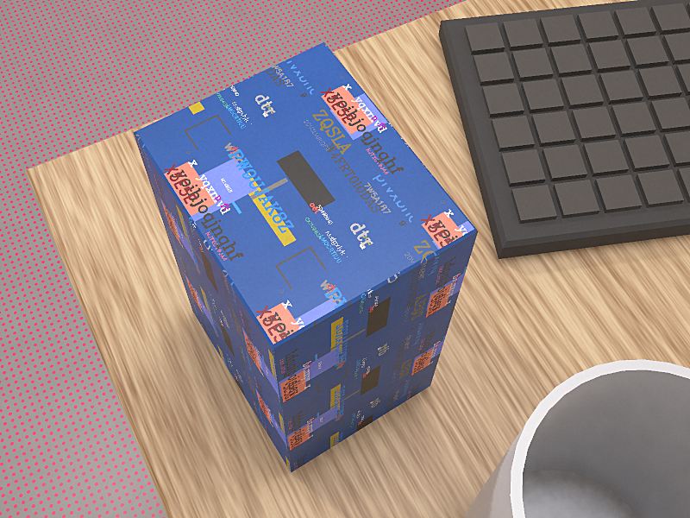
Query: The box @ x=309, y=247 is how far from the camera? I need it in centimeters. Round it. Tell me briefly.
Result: It's 23cm away.
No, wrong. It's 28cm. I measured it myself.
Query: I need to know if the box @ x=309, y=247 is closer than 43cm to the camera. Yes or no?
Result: yes
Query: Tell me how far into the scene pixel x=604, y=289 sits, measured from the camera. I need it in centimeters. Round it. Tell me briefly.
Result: 45cm.
